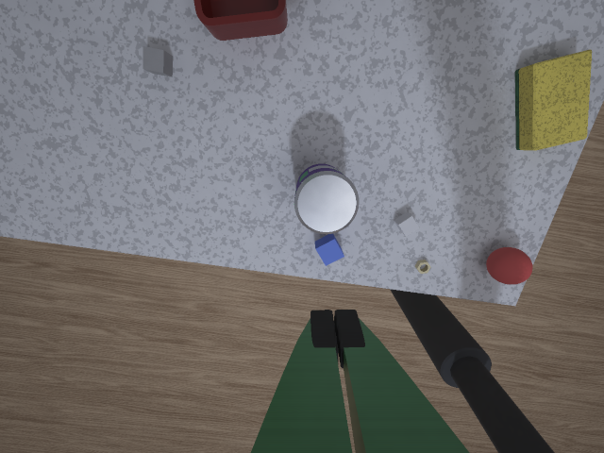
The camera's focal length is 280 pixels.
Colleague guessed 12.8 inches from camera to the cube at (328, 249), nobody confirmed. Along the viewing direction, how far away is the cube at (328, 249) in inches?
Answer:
around 16.3 inches
